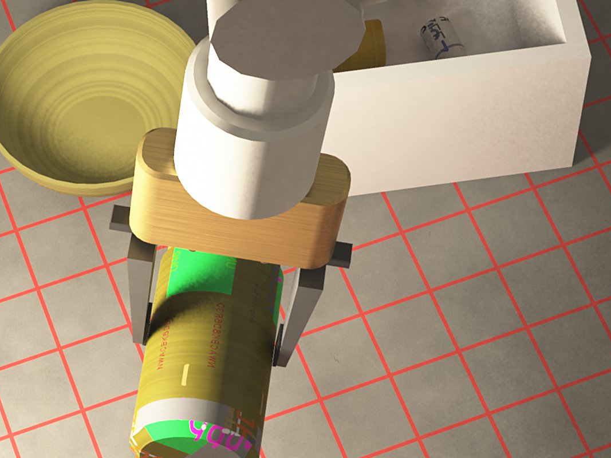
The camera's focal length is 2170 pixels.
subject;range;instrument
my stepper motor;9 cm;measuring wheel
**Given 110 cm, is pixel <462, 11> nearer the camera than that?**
no

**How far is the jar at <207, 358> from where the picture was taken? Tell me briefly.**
The camera is separated from the jar at <207, 358> by 106 cm.

